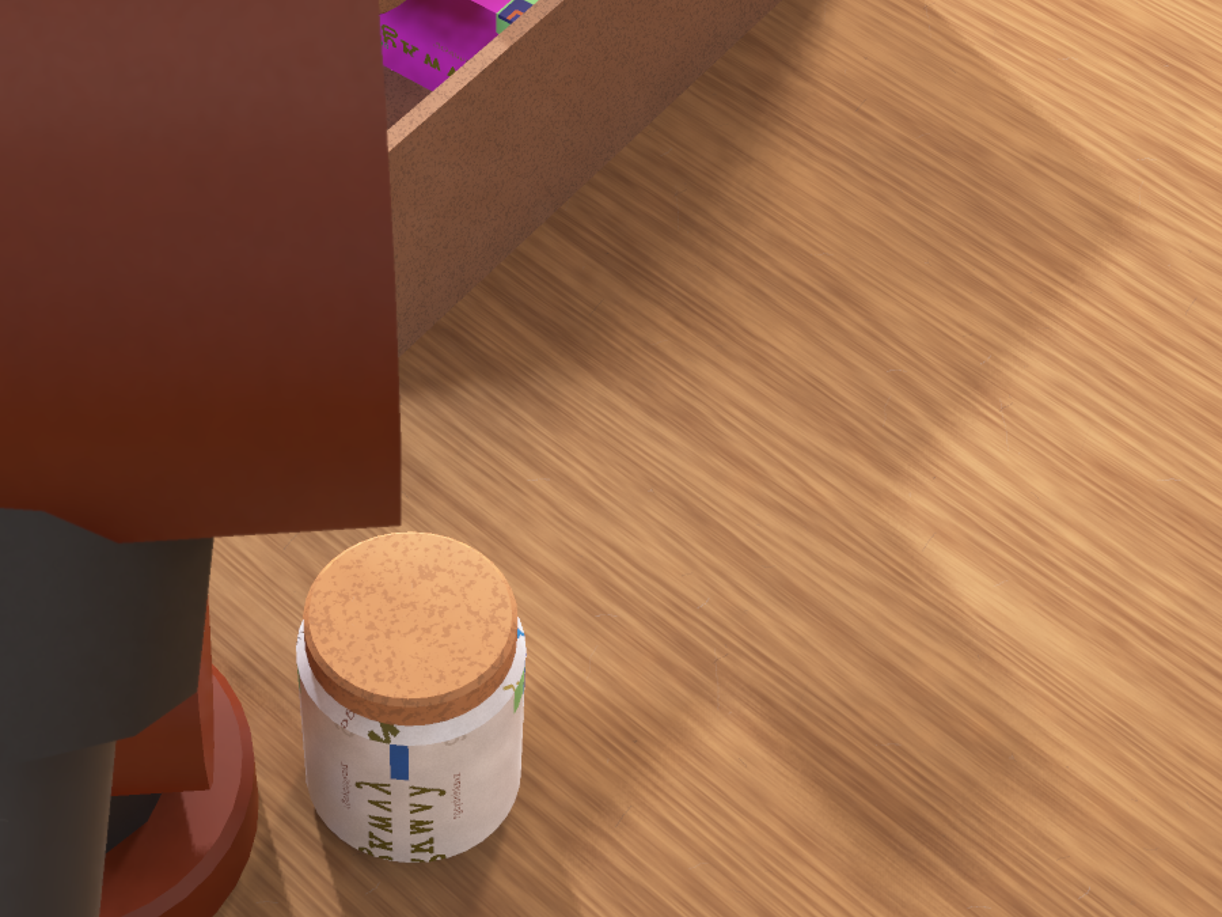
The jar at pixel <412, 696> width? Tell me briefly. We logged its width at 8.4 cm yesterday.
Edge to edge, the jar at pixel <412, 696> spans 8.4 cm.

